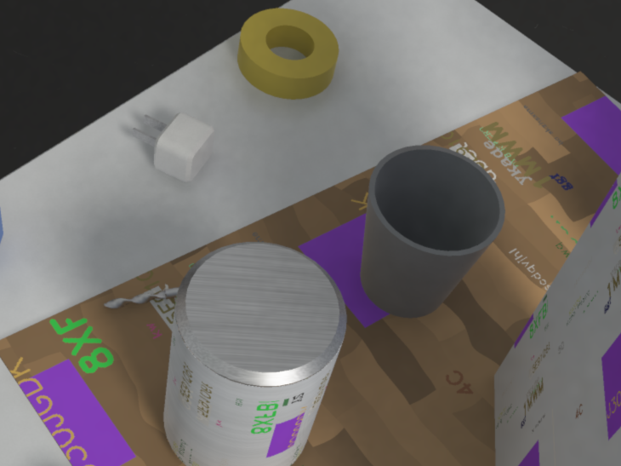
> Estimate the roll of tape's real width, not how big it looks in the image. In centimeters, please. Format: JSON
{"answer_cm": 6.2}
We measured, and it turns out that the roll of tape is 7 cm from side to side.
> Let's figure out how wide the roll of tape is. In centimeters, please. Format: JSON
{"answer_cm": 7}
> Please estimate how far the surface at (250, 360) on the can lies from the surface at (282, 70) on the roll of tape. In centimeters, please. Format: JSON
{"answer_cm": 32.1}
